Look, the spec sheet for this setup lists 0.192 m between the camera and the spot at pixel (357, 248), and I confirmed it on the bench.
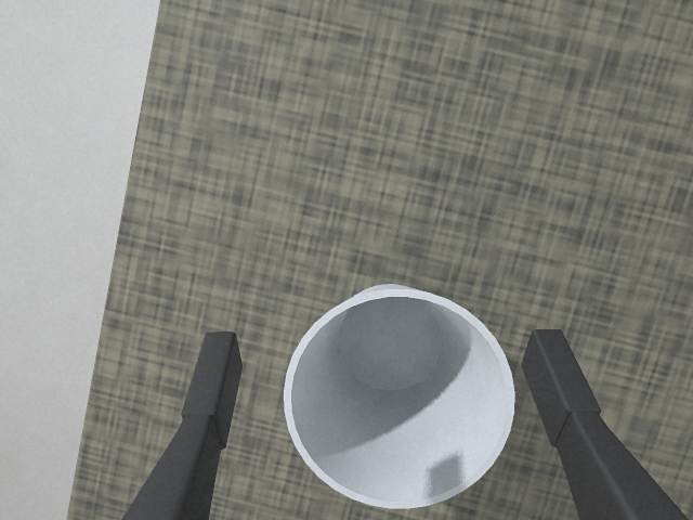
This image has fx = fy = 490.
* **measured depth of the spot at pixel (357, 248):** 0.192 m
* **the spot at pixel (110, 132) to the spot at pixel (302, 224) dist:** 0.759 m
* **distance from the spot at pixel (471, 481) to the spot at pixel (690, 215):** 0.132 m
